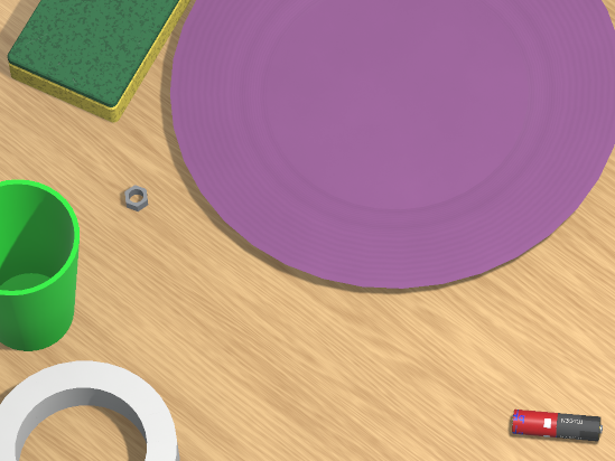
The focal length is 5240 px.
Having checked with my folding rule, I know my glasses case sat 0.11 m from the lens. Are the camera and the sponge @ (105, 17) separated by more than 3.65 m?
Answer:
no
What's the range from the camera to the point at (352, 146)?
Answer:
about 3.1 m
